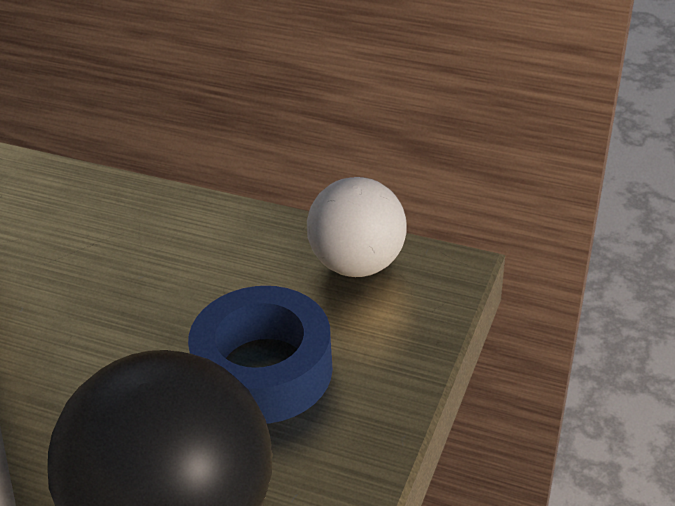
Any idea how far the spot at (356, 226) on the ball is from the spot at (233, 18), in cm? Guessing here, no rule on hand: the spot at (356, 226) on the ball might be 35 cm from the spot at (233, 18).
roughly 38.7 cm
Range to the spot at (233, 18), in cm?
roughly 73.9 cm
